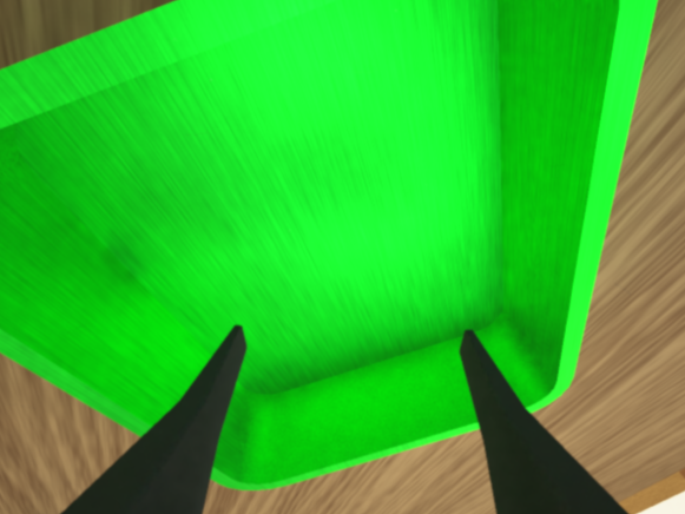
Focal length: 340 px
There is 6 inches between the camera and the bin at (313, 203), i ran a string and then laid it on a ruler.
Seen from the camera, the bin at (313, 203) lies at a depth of 6 inches.
